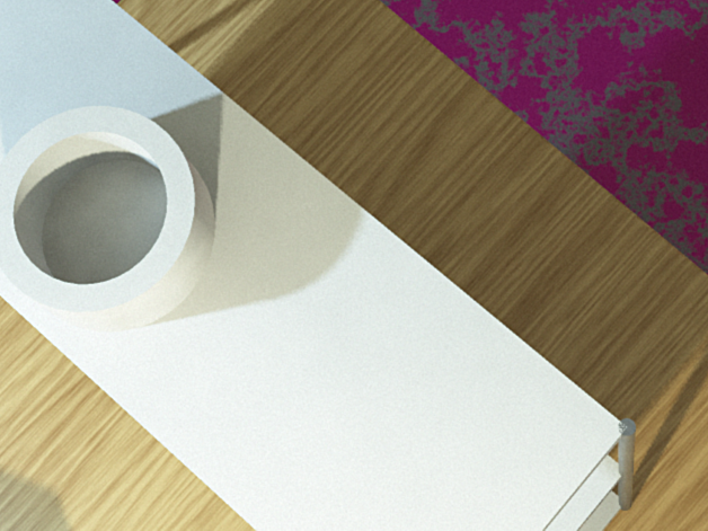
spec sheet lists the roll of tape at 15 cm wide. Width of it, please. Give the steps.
Real span: about 15.0 cm (from the question)
Answer: 15.0 cm
